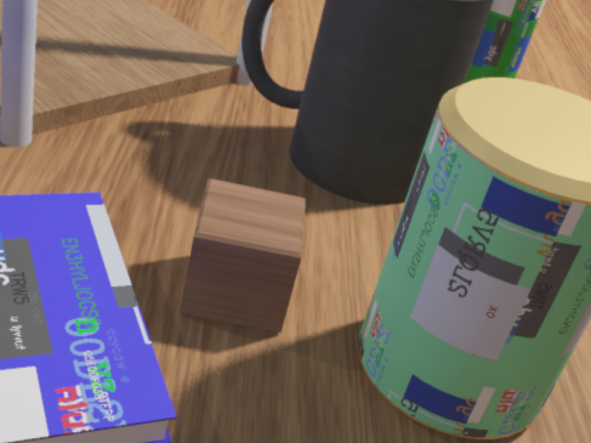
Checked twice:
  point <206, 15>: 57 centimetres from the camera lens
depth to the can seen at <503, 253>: 25 centimetres.
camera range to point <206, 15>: 57 centimetres.
